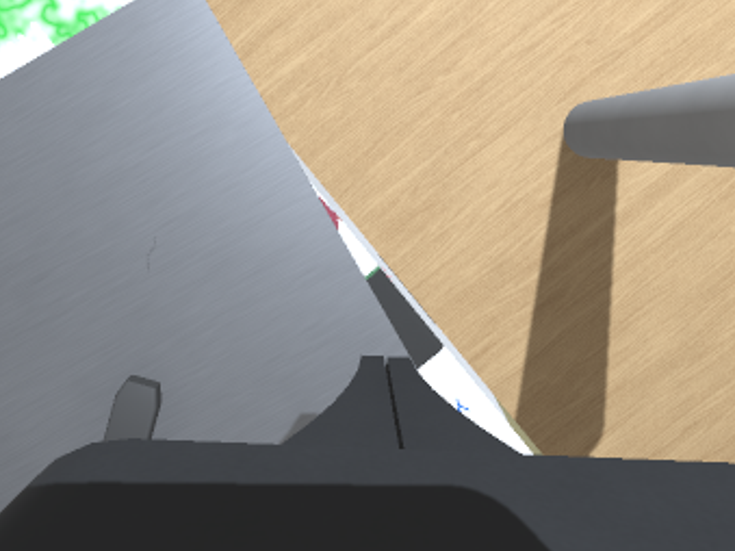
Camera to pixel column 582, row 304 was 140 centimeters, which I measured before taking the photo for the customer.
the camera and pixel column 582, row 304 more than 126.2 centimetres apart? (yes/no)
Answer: Yes
